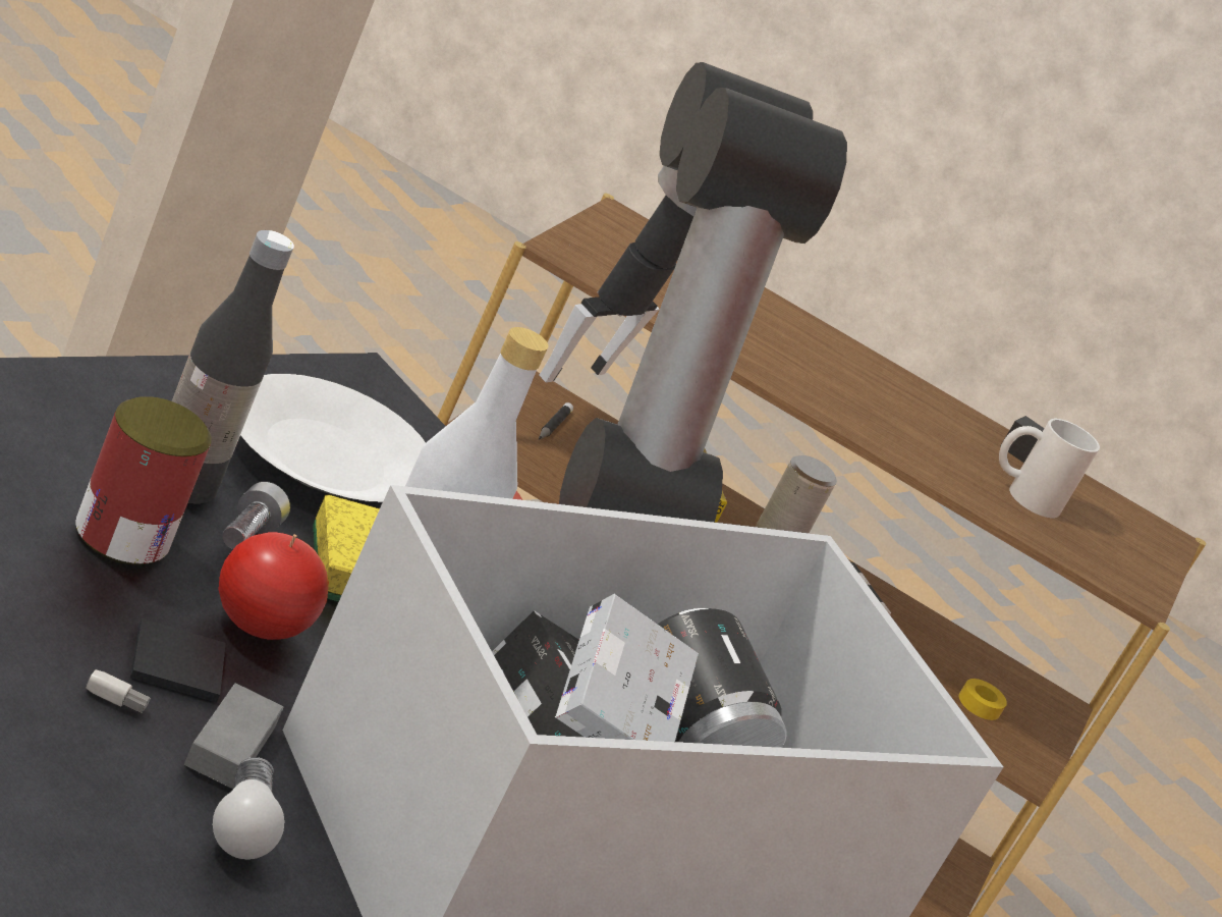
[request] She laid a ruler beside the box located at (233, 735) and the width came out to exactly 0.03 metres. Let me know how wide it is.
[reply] 0.03 metres
